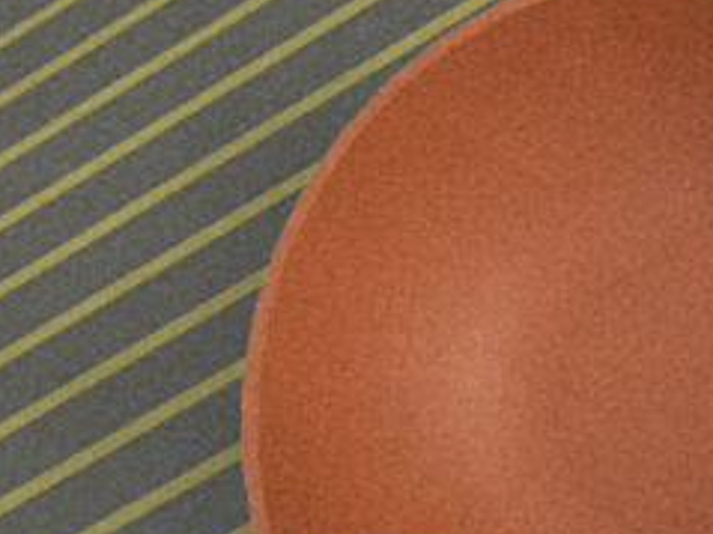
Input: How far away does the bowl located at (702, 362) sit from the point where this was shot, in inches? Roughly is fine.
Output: 7 inches
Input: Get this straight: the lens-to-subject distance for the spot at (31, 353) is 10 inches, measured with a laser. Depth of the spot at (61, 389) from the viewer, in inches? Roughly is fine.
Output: 10 inches
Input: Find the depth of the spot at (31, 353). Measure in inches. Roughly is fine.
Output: 10 inches
